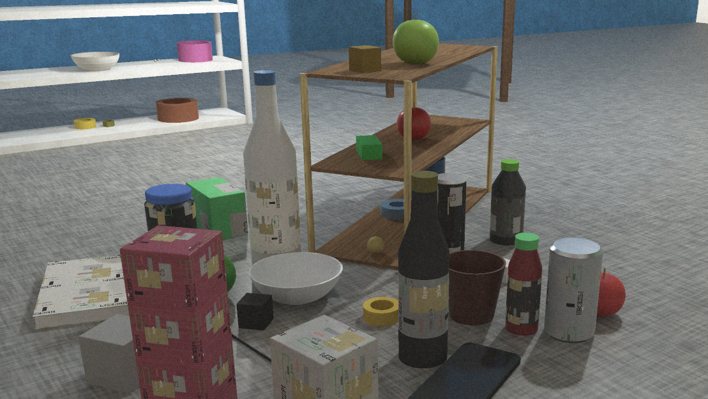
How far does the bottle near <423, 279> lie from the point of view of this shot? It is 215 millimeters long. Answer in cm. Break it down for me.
Physical size = 21.5 cm (given)
Endpoints: (423, 171), (423, 367)
Apparent size = 367 - 171 = 196 px
Focal length ≈ 770 px
Distance = focal length · physical size / apparent size = 770 · 21.5 / 196 = 84.5 cm
